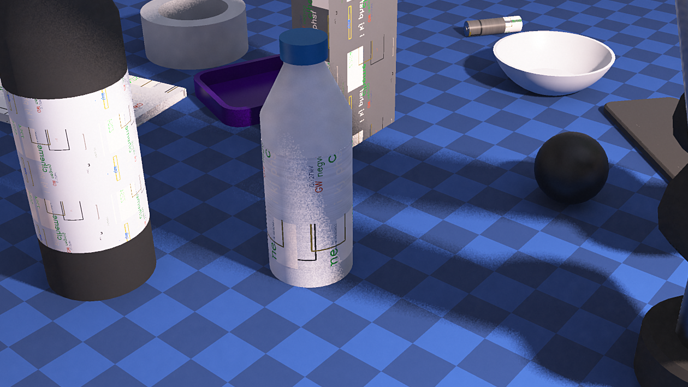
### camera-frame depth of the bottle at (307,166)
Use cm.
54.8 cm.

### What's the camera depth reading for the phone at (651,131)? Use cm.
77.4 cm.

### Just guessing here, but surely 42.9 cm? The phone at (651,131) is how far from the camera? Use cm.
77.4 cm.

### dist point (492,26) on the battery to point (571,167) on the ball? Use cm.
38 cm.

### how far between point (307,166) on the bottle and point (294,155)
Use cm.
1.1 cm.

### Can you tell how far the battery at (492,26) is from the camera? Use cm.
99 cm.

